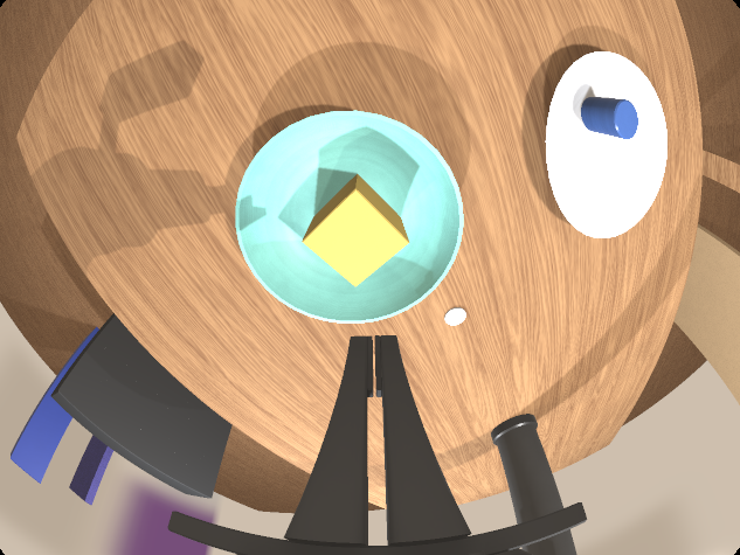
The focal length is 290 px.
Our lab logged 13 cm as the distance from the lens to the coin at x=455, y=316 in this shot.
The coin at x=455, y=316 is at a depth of 13 cm.
